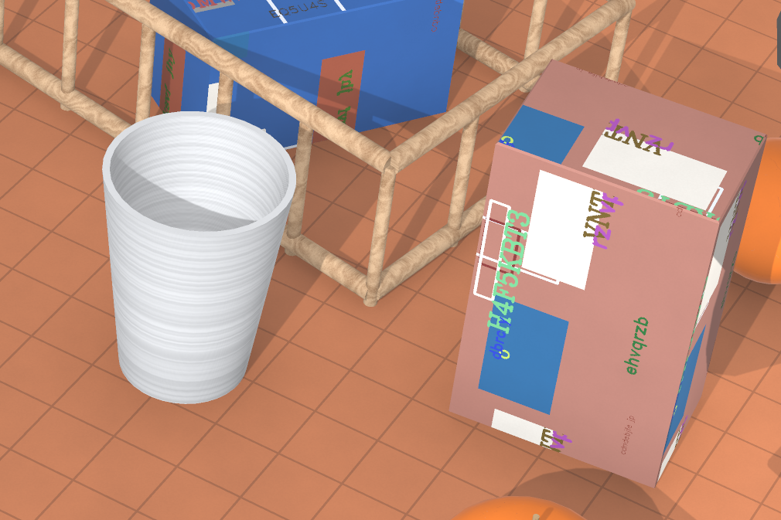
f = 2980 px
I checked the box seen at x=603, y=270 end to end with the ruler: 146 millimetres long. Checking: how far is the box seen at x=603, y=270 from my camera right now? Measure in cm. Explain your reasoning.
Actual size ≈ 14.6 cm (from the question)
Edges: (552, 450), (643, 91)
Apparent size = sqrt((643 - 552)^2 + (450 - 91)^2) = 370 px
Distance = focal length * actual size / apparent size = 2980 * 14.6 / 370 = 117.6 cm
